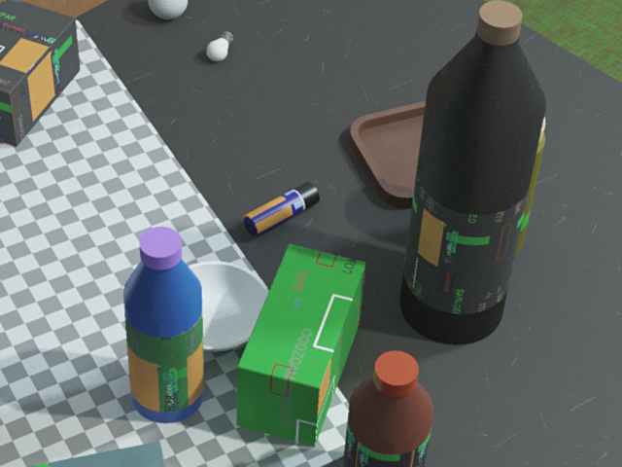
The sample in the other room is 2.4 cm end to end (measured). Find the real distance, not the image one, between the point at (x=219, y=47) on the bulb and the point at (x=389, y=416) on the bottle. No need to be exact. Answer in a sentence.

The 3D distance between the point at (x=219, y=47) on the bulb and the point at (x=389, y=416) on the bottle comes to 54 cm.

